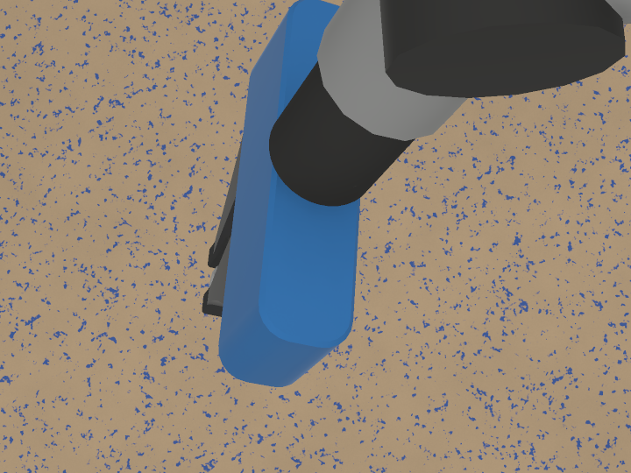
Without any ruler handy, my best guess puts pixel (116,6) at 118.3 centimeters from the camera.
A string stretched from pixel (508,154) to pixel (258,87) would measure 23.8 centimeters.
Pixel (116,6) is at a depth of 68.2 centimeters.
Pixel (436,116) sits 34.6 centimeters from the camera.
